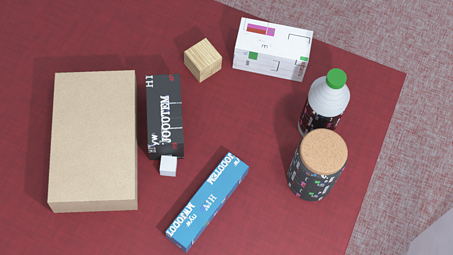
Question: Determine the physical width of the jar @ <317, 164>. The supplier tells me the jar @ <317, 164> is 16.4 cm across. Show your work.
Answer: True size ~ 16.4 cm (given)
Answer: 16.4 cm
